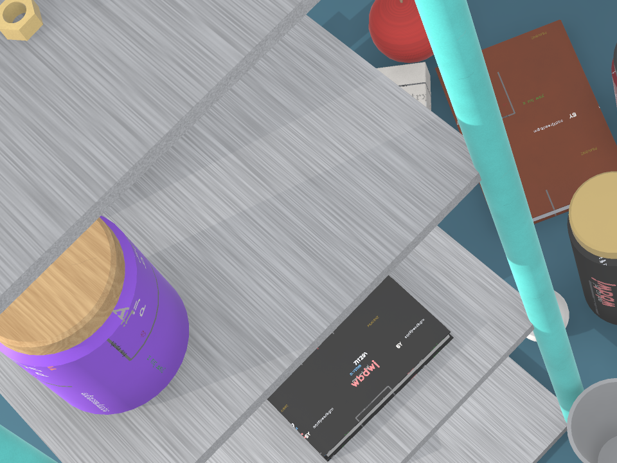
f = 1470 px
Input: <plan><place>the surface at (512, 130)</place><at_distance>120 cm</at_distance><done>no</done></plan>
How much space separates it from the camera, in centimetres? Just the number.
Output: 128.2
